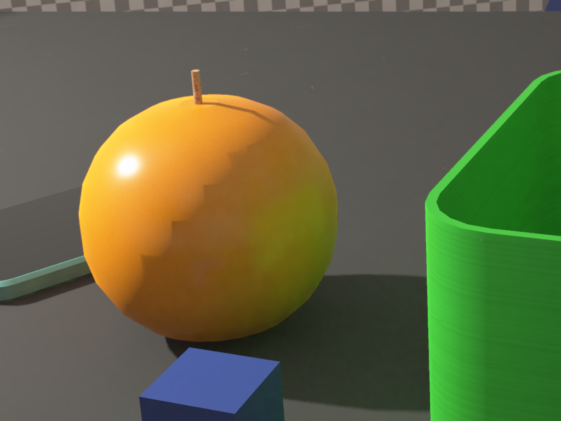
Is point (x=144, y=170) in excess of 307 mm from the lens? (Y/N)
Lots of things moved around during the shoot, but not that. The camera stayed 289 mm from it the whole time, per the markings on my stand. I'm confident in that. N
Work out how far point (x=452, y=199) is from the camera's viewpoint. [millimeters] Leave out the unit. 257
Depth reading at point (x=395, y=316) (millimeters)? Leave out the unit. 325
